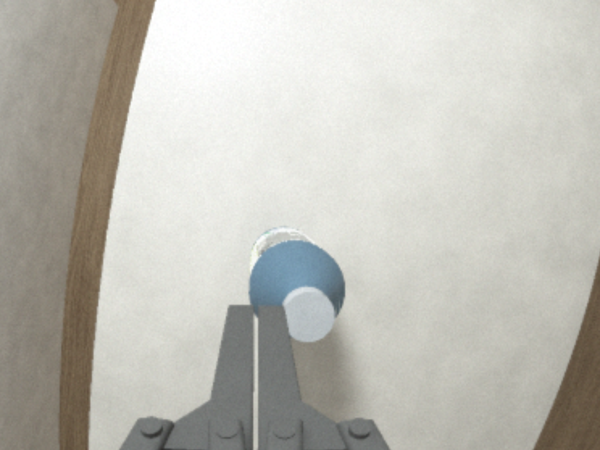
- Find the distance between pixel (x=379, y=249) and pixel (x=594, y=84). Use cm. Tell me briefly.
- approx 39.3 cm
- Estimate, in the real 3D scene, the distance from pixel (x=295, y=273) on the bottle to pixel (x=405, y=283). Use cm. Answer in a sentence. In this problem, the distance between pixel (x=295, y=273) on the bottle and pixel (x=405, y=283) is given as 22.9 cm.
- No need to estimate: it's 22.9 cm.
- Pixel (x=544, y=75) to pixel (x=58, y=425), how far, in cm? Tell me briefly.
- 145.3 cm
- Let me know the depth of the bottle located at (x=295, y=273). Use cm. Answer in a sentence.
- It's 26.9 cm away.
